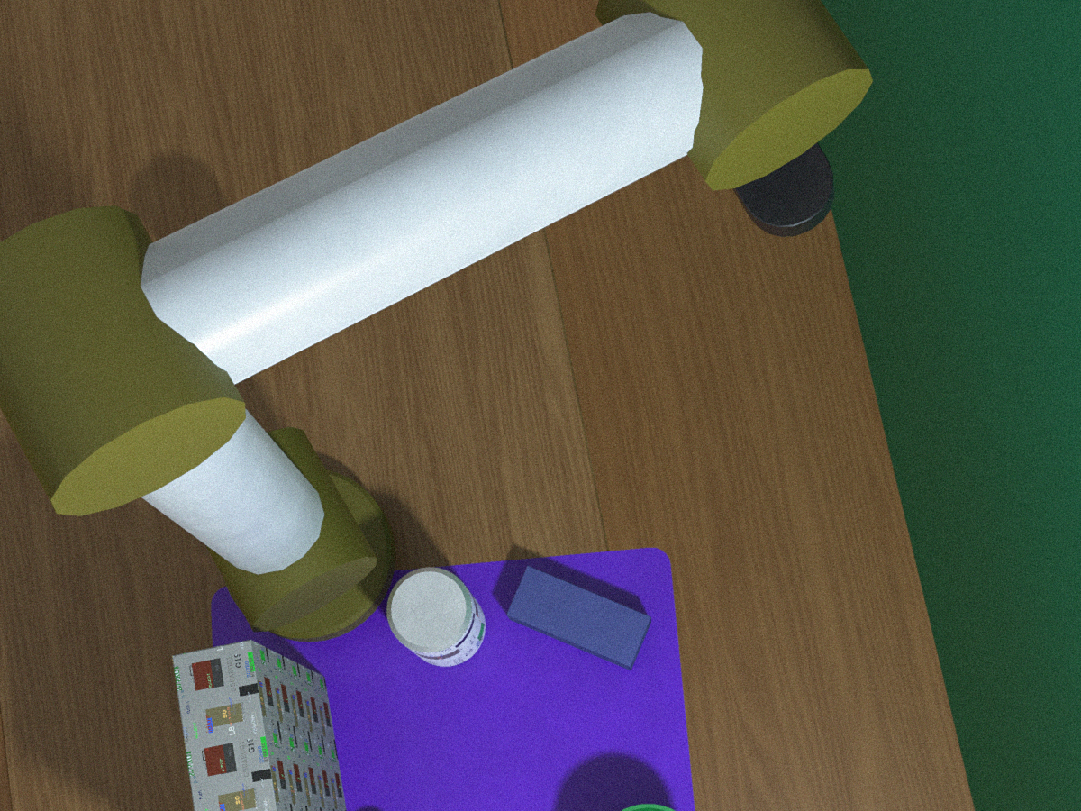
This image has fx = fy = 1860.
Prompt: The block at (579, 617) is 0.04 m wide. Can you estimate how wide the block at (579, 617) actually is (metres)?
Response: 0.04 m

